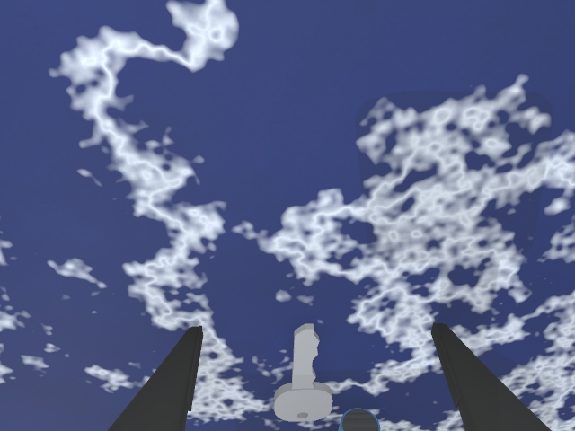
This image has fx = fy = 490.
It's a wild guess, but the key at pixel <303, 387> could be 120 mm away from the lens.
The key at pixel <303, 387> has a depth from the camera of 166 mm.
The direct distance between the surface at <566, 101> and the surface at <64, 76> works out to 106 mm.
